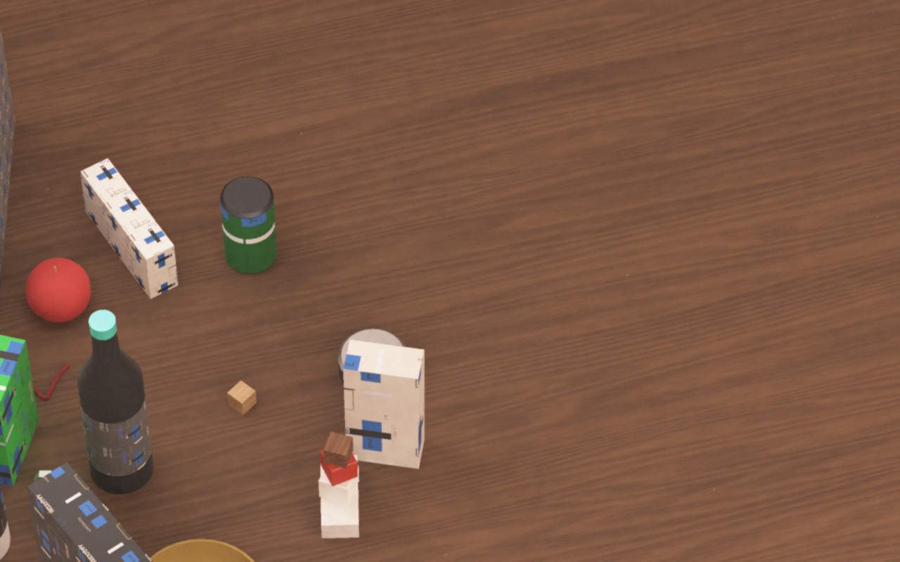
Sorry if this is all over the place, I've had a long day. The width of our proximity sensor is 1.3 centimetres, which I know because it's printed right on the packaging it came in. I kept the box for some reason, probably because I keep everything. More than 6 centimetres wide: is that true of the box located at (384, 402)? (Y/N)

Y

